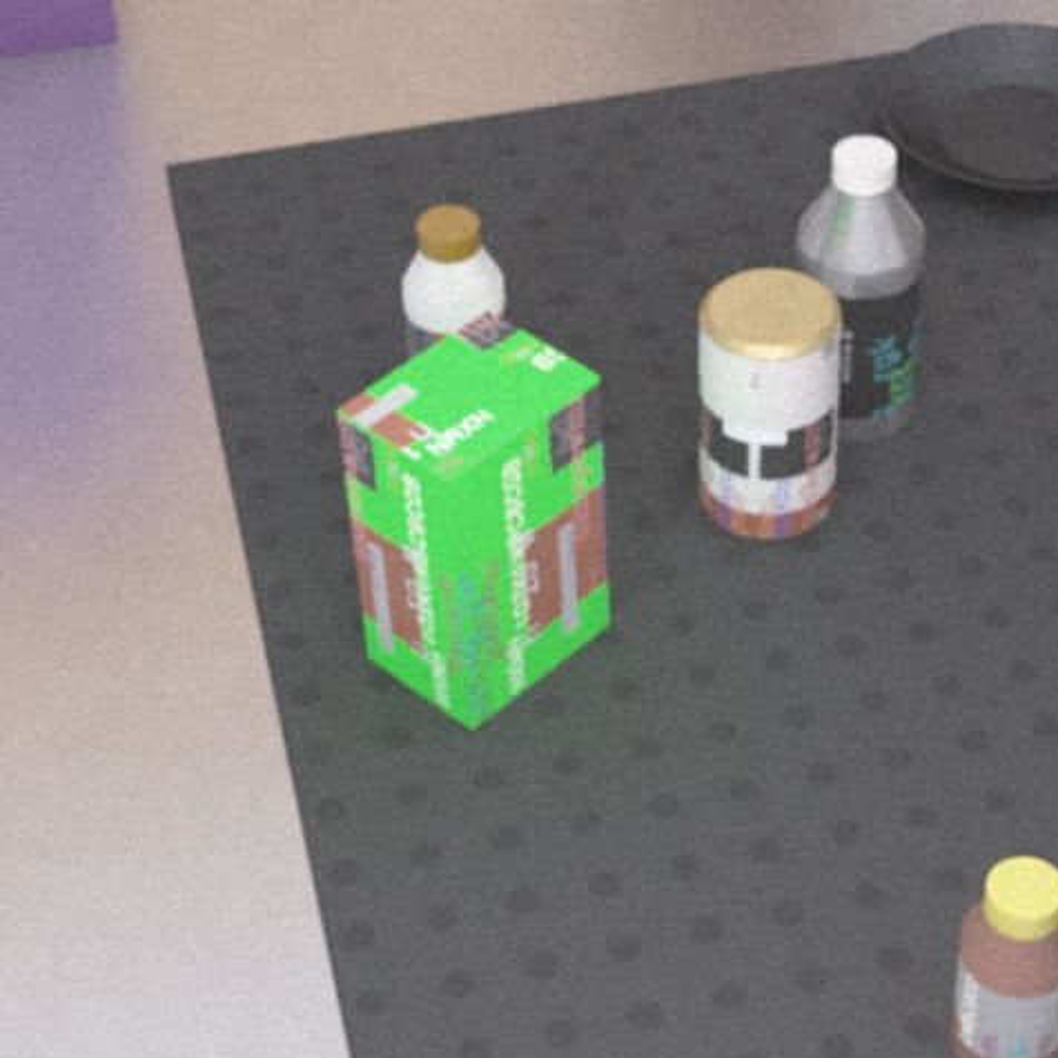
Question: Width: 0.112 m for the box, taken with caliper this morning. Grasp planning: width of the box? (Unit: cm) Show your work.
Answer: Real span = 11.2 cm (your figure)
So the width is 11.2 cm.
